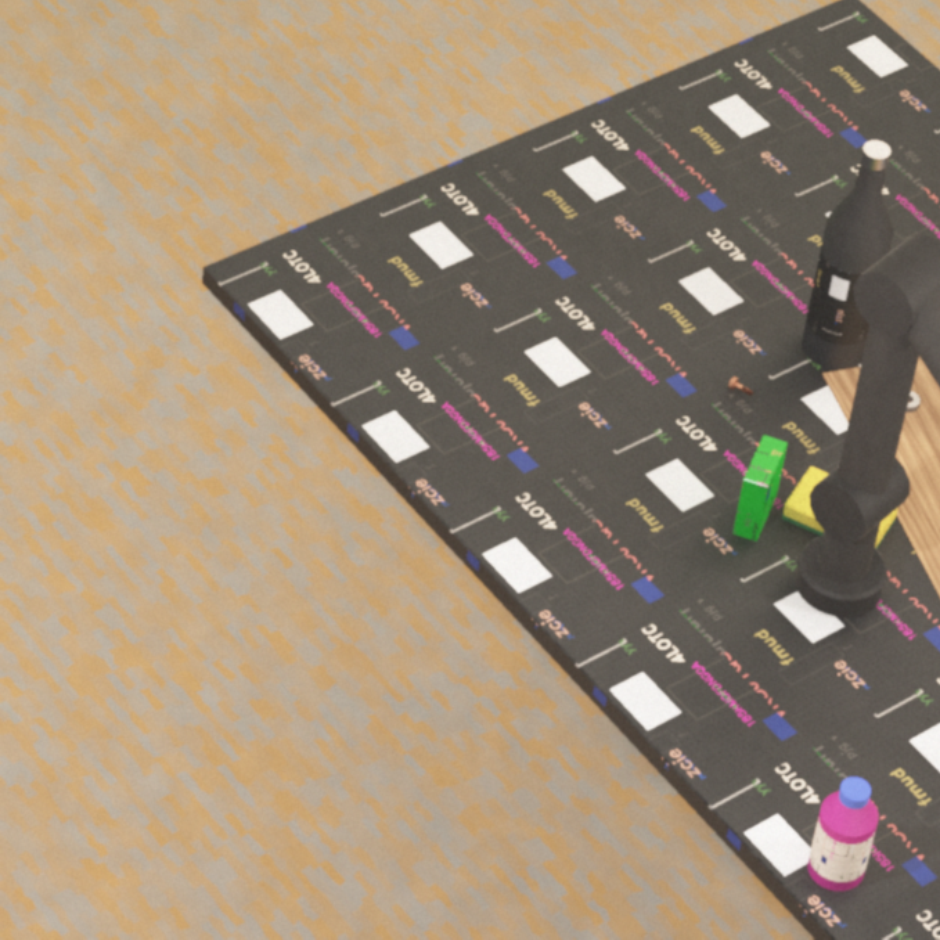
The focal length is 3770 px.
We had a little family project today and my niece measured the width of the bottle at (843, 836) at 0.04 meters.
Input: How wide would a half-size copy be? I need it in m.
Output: 0.02
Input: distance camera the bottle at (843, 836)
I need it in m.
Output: 2.66
